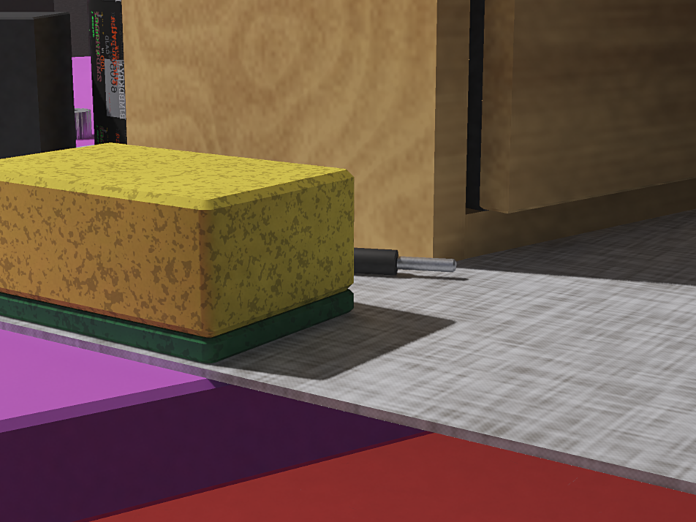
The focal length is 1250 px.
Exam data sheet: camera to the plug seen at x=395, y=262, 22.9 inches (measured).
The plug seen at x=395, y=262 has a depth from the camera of 22.9 inches.
